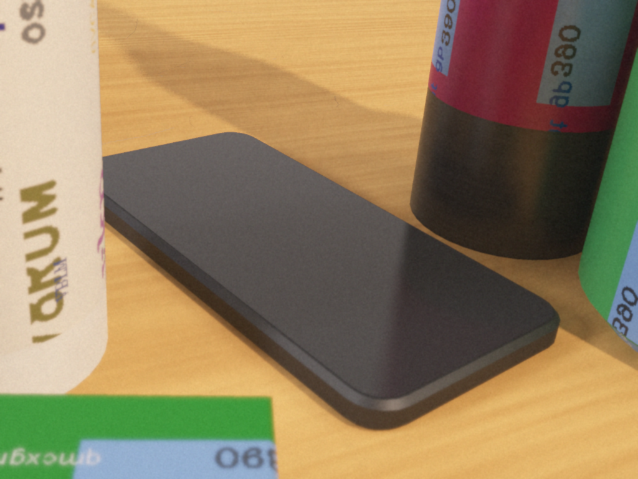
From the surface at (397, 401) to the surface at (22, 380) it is 7 centimeters.
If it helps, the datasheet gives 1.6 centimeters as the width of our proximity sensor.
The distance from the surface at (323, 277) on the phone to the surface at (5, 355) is 8 centimeters.
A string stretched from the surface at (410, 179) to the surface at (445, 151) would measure 5 centimeters.
